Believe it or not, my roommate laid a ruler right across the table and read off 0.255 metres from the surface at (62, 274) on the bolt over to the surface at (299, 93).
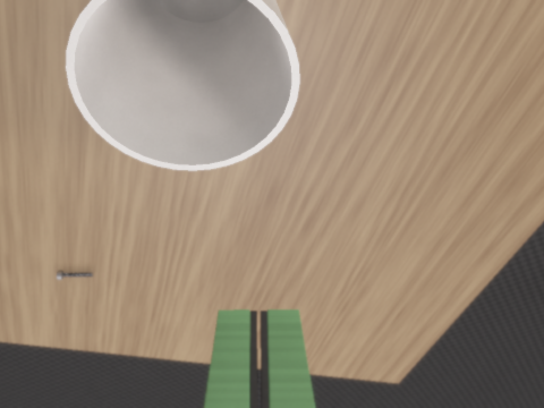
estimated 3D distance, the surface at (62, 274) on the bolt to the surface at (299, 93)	0.255 metres
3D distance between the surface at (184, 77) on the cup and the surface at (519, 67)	0.206 metres
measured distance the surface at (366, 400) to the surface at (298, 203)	1.757 metres
